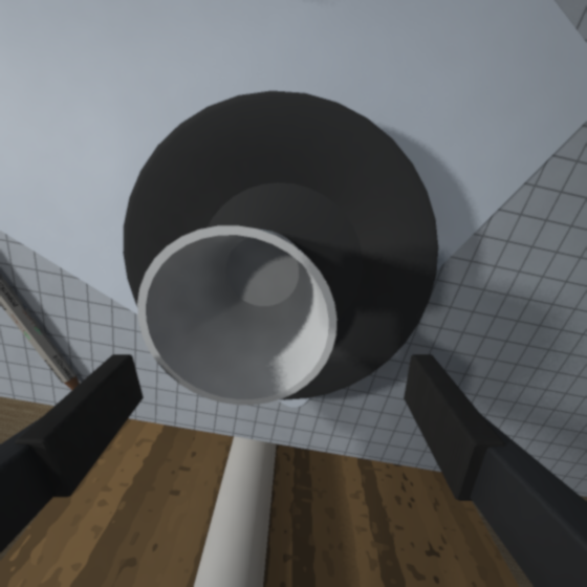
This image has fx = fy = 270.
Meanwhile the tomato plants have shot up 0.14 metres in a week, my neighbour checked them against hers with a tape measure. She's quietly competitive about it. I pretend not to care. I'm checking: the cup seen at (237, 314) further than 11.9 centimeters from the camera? Yep
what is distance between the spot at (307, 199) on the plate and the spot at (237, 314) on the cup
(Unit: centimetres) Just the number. 8.1
